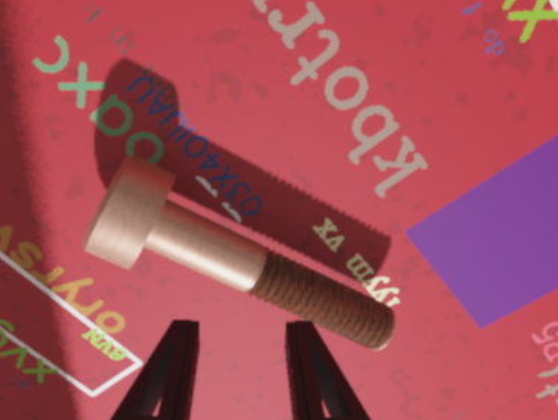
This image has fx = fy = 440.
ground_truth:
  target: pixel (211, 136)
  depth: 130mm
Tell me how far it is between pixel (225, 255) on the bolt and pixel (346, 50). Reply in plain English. The distance from pixel (225, 255) on the bolt to pixel (346, 50) is 67mm.
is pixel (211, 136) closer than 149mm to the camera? Yes
